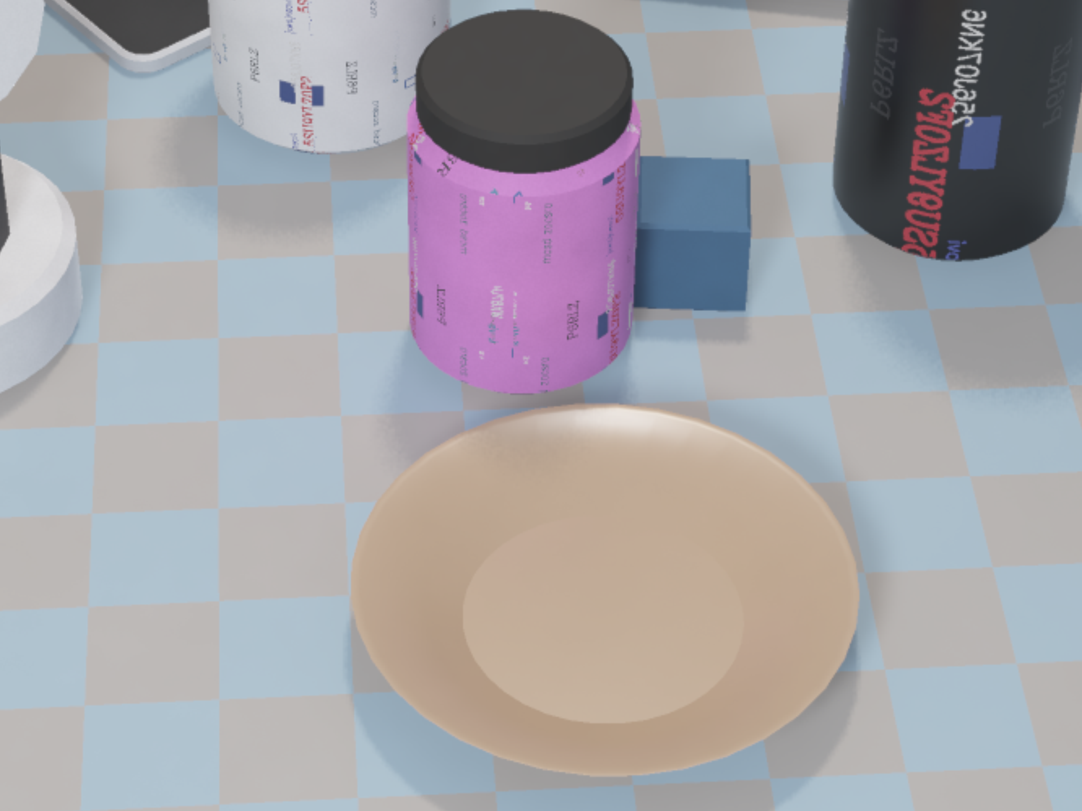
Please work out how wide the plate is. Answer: 5.8 inches.
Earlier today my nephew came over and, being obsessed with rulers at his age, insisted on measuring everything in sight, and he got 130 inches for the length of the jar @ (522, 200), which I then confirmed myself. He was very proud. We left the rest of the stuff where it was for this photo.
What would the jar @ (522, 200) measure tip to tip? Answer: That 130 inches doesn't fit this picture. I'd estimate 4.8 inches.
